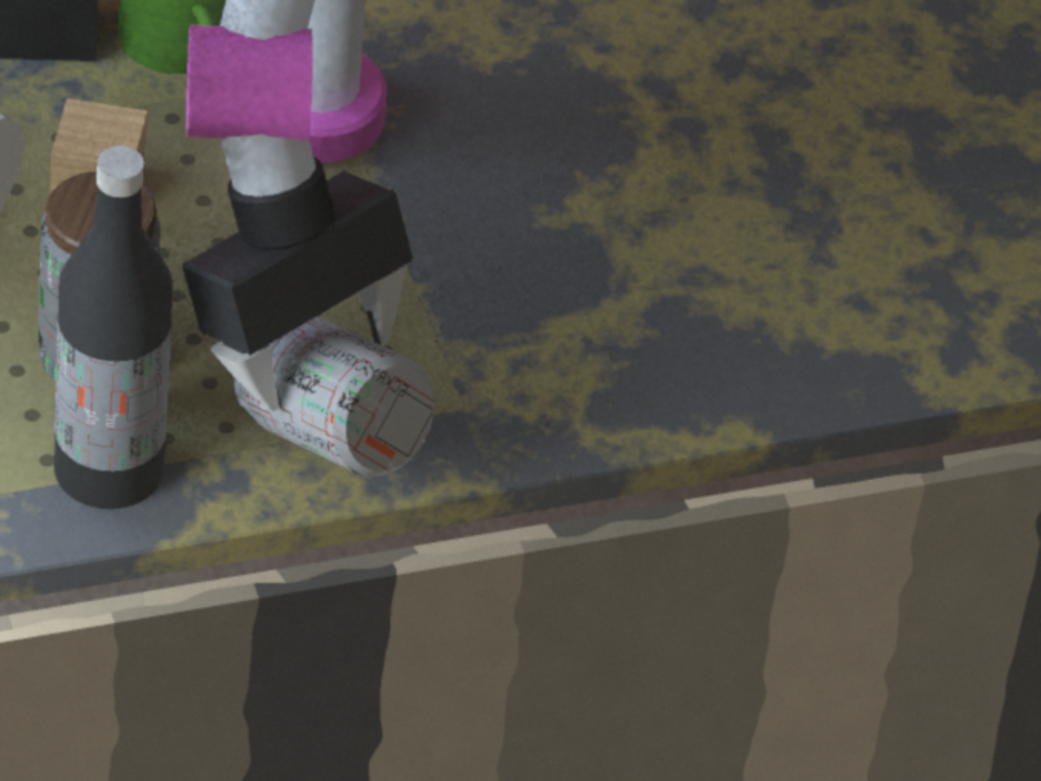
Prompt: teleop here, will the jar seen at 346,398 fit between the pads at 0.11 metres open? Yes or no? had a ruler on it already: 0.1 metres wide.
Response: Yes

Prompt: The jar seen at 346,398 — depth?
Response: The camera is 3.42 metres from the jar seen at 346,398.

